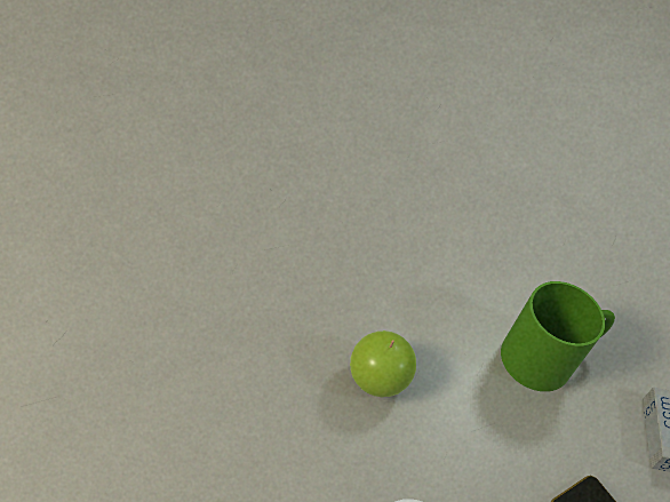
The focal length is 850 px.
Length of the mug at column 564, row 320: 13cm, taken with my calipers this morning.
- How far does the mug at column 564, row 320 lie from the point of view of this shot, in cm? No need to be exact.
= 103
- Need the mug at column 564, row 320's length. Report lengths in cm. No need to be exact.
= 13
